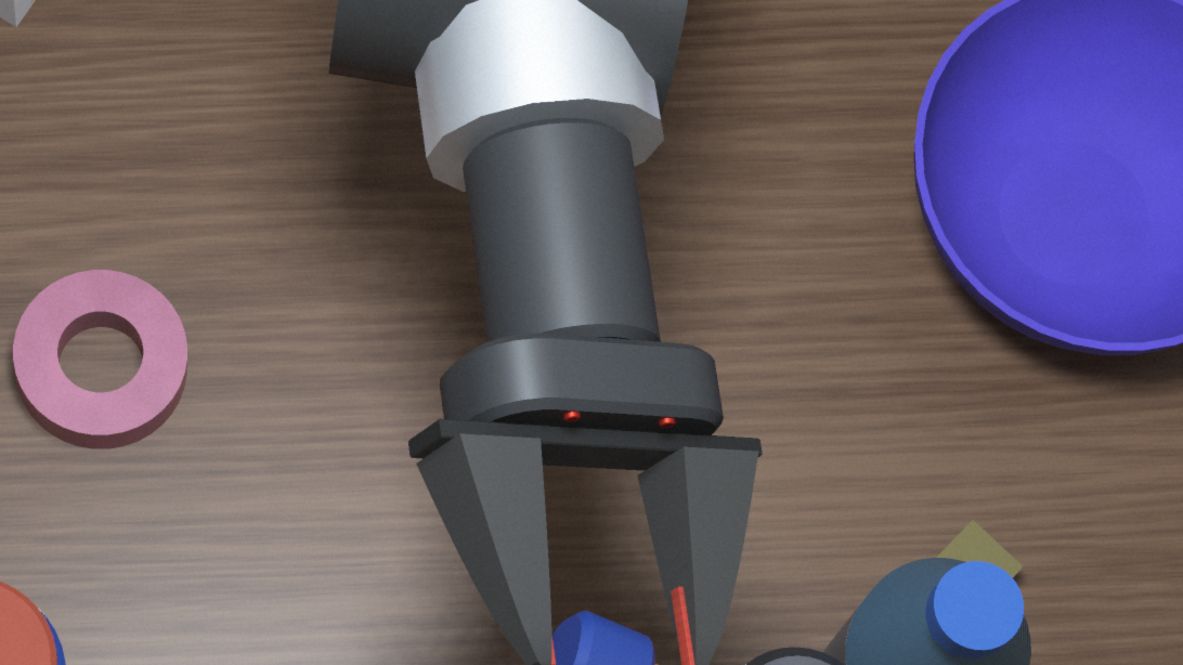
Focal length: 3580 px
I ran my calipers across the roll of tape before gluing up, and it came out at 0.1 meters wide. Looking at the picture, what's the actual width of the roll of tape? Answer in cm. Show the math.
Actual span = 10.0 cm (your figure)
There's nothing to calculate: the width is 10.0 cm.
